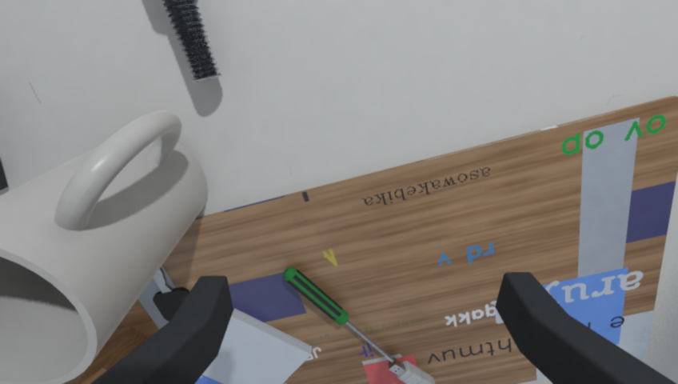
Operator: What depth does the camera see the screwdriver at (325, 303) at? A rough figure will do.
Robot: Around 25 centimetres.
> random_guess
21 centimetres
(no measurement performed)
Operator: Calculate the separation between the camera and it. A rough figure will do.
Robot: Its depth is about 25 centimetres.
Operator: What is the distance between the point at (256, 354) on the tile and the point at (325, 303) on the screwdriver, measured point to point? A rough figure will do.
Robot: It comes to 8 centimetres.
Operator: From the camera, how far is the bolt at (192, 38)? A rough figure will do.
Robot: The bolt at (192, 38) sits about 17 centimetres away.
